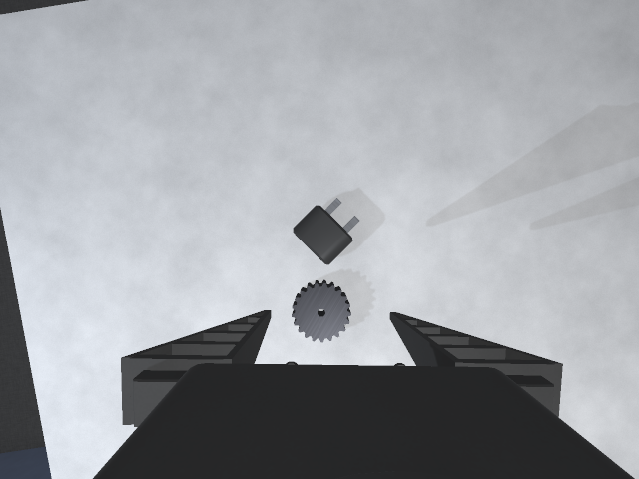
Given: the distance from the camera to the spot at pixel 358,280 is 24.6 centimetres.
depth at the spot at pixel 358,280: 24.6 centimetres
